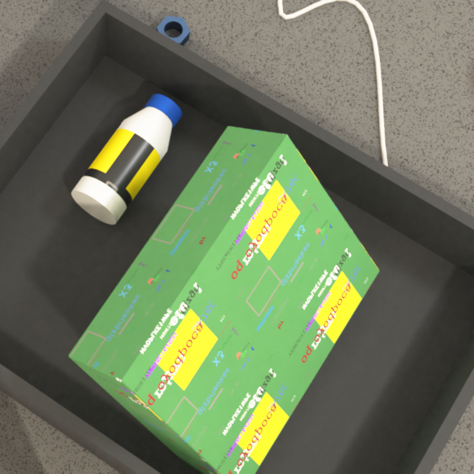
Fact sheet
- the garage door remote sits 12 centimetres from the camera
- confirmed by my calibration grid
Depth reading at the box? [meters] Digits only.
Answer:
0.685
